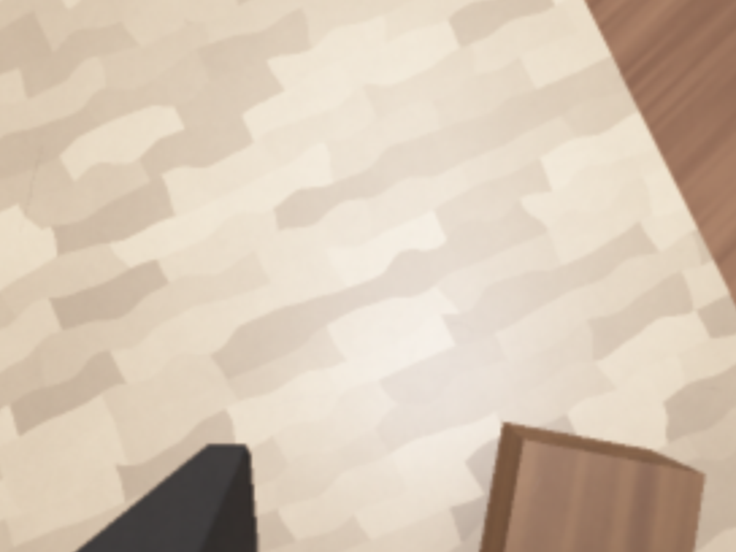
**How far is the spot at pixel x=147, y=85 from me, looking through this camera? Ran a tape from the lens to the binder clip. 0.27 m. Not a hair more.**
0.241 m.

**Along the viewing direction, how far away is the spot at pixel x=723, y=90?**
0.235 m.

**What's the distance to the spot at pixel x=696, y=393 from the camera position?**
0.228 m.

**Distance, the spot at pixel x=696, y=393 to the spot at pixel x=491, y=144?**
0.09 m.

